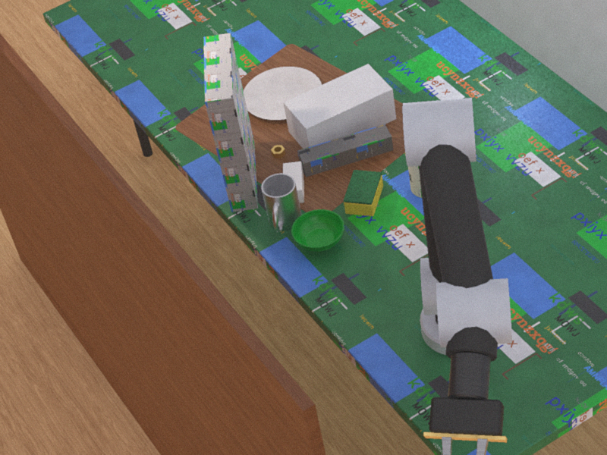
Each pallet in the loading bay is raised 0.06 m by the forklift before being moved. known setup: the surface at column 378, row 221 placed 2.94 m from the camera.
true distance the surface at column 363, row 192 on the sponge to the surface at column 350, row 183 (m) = 0.04
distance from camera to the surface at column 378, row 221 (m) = 2.94
